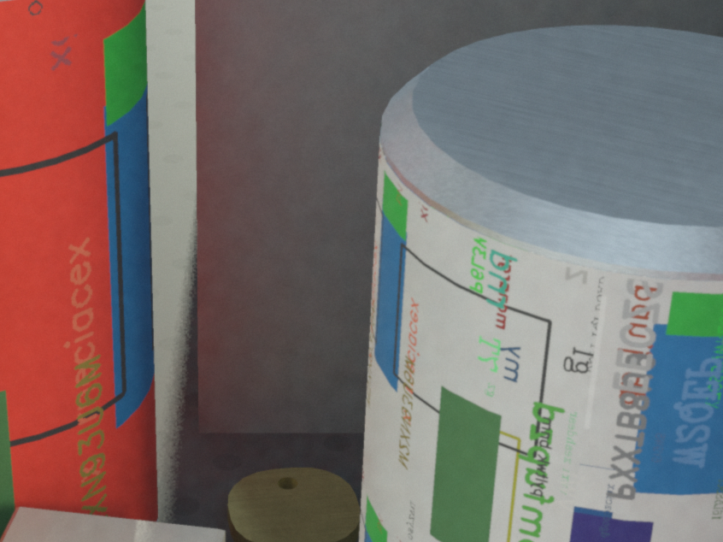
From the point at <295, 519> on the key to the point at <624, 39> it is 11.8 centimetres.
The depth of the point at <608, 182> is 20.1 centimetres.
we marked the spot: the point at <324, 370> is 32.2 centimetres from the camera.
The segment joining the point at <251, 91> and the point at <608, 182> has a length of 11.3 centimetres.
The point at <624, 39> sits 23.4 centimetres from the camera.
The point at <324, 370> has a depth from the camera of 32.2 centimetres.
